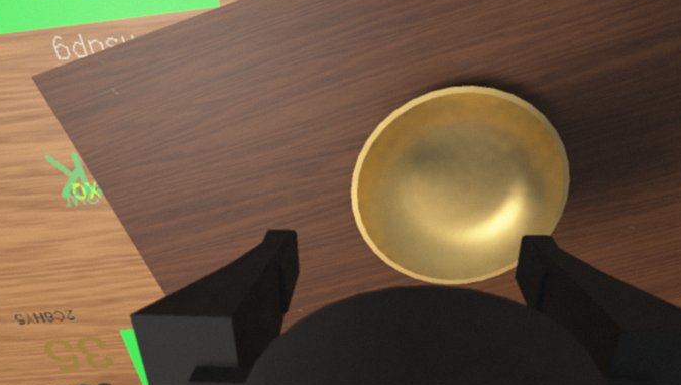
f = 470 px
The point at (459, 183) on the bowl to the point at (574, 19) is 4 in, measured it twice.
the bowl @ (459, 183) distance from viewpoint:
10.7 in
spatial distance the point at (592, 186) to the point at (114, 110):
10.9 in
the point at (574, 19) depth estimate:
9.3 in
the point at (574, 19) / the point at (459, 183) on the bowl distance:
4 in
